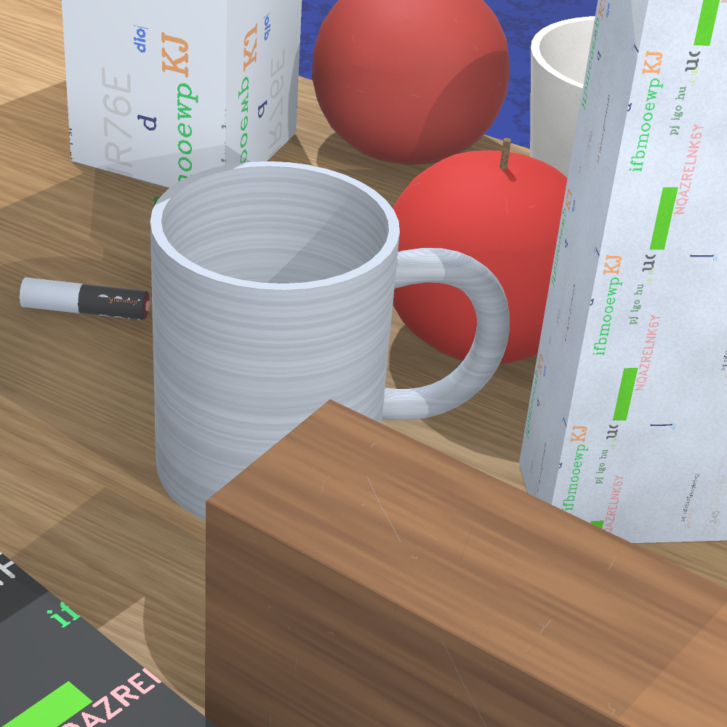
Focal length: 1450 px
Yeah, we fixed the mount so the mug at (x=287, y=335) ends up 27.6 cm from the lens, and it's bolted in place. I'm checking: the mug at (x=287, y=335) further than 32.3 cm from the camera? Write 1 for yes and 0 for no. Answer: 0
